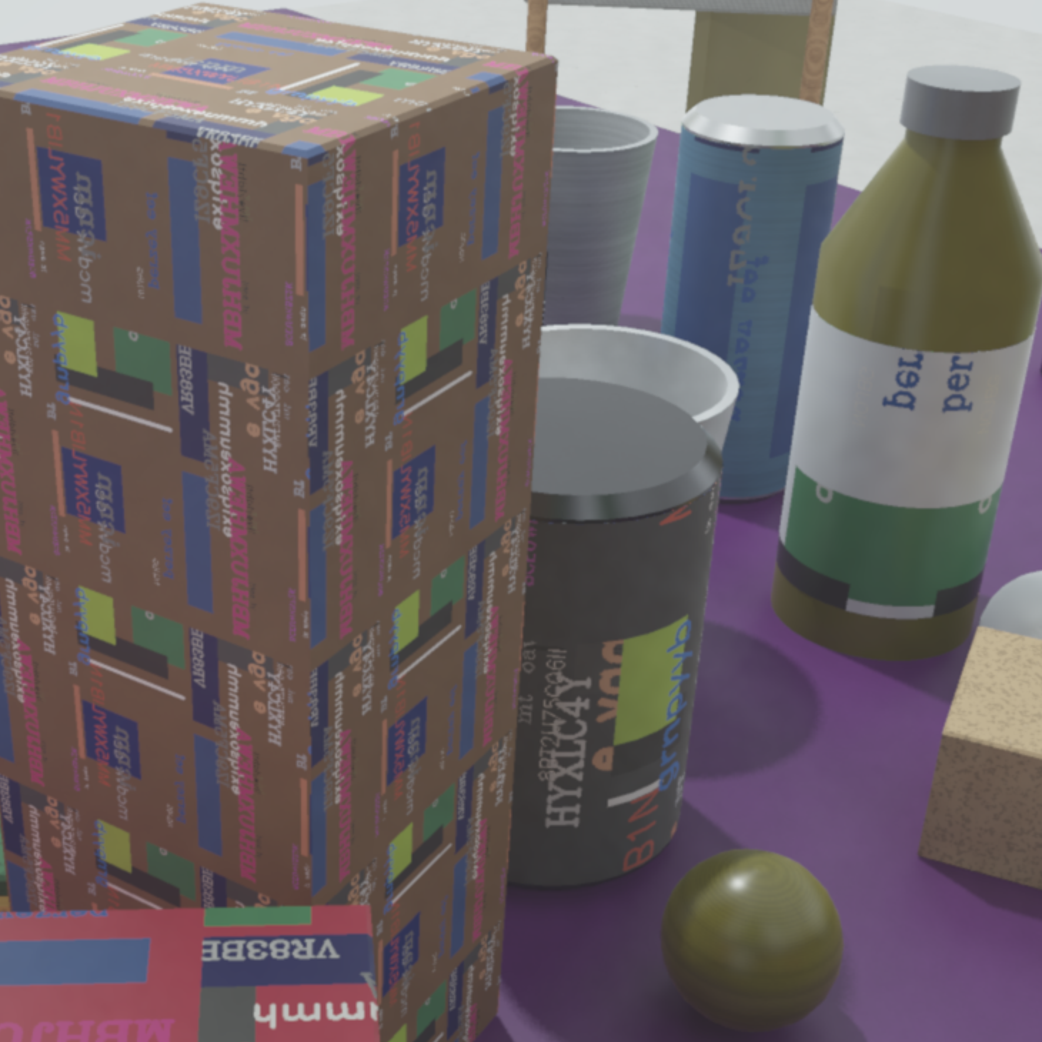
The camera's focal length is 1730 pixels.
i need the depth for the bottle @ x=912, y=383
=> Around 484 mm
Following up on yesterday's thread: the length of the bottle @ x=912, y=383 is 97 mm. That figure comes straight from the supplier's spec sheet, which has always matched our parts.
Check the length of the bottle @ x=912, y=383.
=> 97 mm
